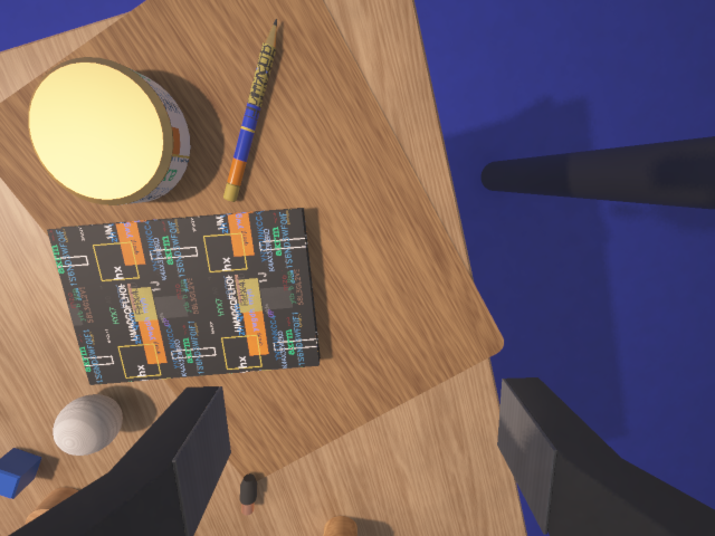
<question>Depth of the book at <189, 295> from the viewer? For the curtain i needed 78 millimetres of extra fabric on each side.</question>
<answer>roughly 268 millimetres</answer>
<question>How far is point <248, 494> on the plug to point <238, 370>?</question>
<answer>roughly 114 millimetres</answer>
